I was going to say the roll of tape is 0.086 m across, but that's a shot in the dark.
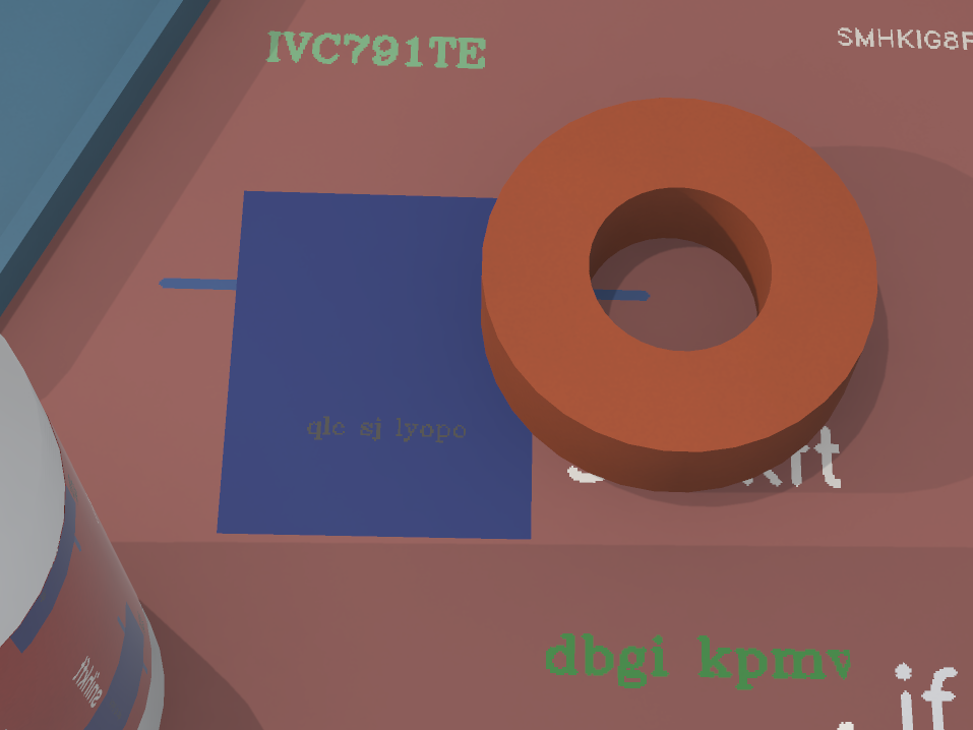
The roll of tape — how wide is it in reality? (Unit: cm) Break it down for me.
Distance ≈ 34.3 cm
Opposite edges: (481, 294), (876, 294)
Span in the image = 876 - 481 = 395 px
Focal length ≈ 1980 px
Physical span = distance · span in the image / focal length = 34.3 · 395 / 1980 = 6.8 cm
